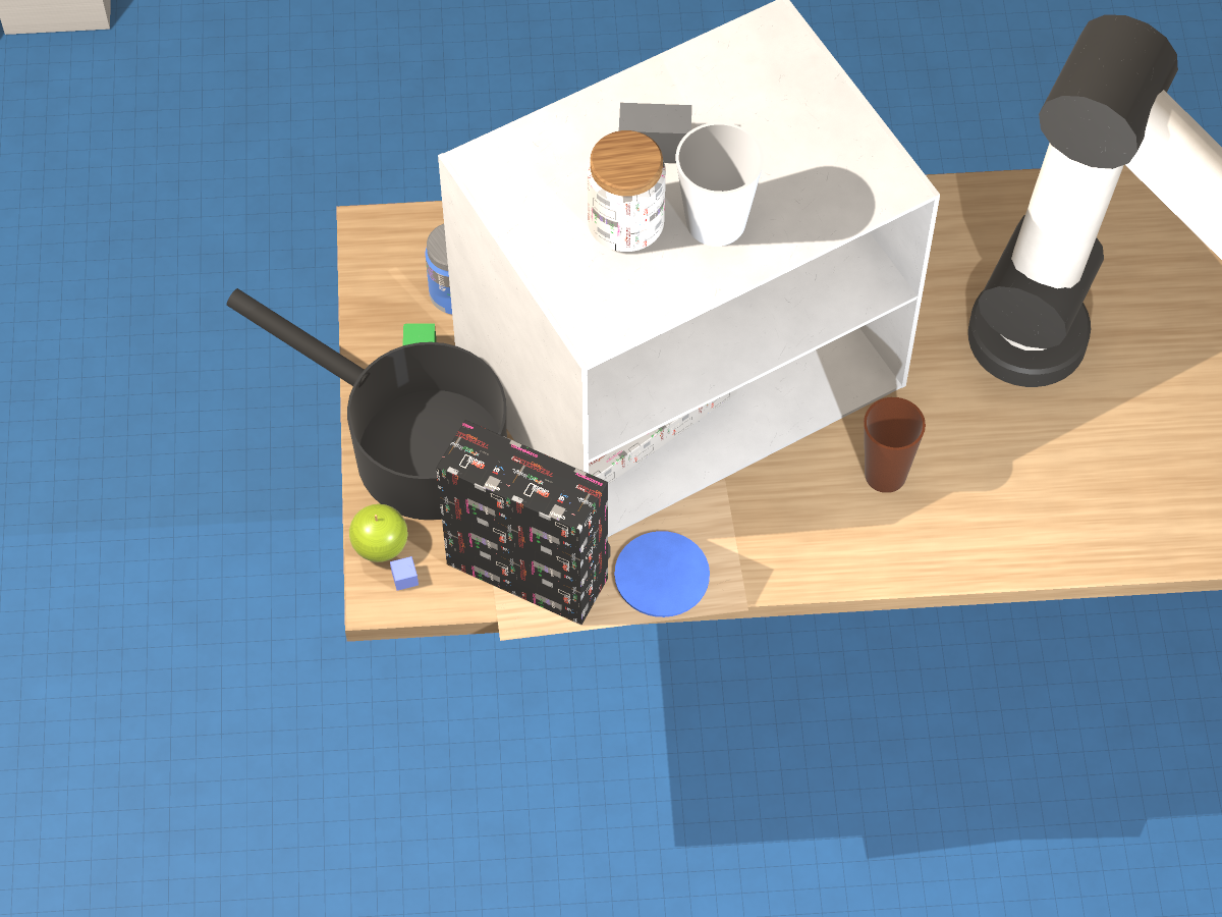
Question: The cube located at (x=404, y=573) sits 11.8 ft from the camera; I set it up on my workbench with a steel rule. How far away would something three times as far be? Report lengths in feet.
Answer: 35.4 ft.

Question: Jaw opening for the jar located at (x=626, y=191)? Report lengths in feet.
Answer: 0.3 ft.

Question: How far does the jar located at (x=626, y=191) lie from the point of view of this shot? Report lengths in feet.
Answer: 10.6 ft.

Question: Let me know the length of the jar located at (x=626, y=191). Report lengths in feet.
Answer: 0.5 ft.

